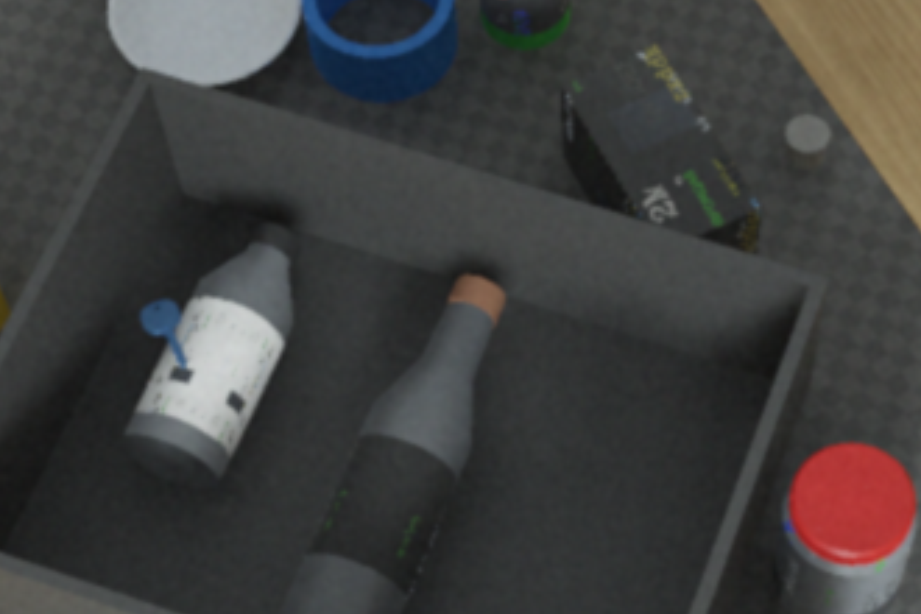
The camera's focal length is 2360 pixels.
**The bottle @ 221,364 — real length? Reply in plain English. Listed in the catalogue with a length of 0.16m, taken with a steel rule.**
The span of the bottle @ 221,364 along its longest direction is 0.16m.

